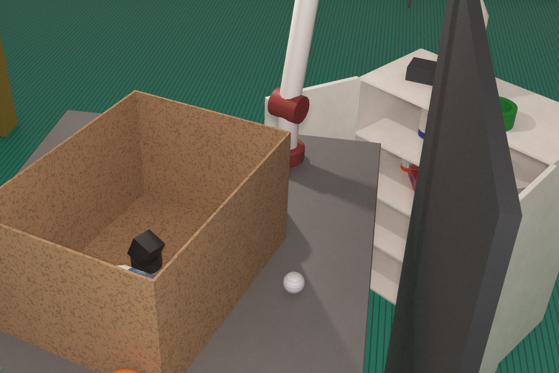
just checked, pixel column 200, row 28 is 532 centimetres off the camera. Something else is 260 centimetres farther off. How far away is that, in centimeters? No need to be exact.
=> 792
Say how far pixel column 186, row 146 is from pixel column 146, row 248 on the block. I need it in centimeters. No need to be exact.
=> 28
